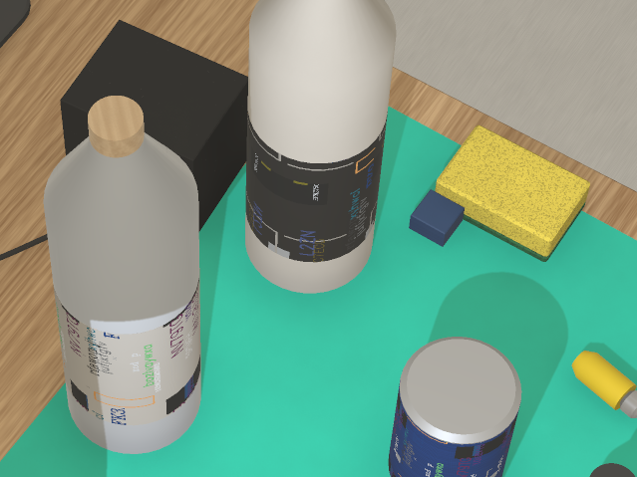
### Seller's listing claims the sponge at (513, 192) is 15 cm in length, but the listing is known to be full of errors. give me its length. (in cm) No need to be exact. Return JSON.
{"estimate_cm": 9}

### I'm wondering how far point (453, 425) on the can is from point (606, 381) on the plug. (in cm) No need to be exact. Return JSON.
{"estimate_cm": 16}

